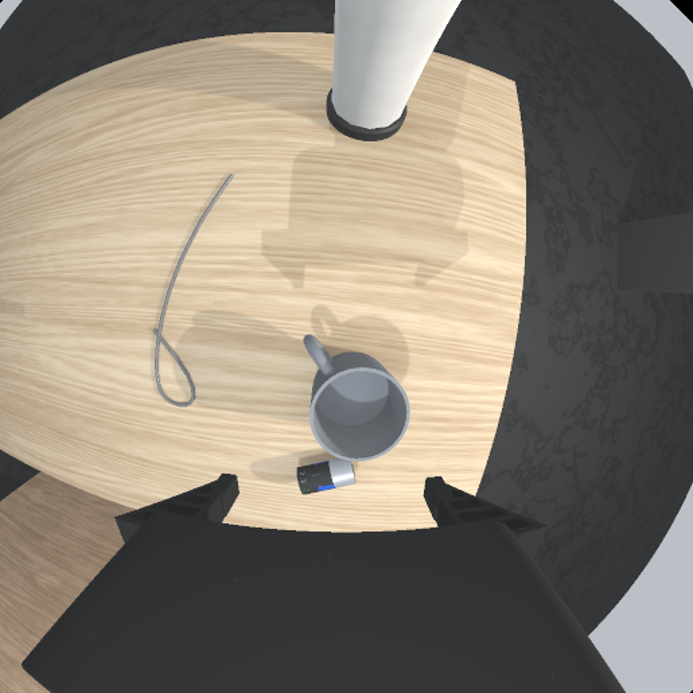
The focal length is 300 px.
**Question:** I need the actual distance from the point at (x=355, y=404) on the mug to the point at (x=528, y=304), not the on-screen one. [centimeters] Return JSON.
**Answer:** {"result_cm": 110.2}

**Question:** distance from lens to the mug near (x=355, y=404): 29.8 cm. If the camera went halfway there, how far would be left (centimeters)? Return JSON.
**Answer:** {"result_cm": 14.9}

